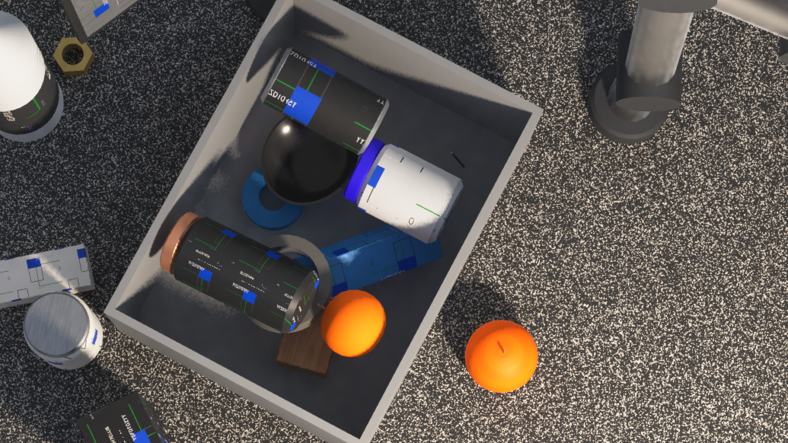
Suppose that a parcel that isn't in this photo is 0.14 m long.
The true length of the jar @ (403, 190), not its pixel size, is 0.11 m.
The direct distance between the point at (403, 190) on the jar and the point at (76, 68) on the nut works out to 0.41 m.
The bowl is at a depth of 2.28 m.
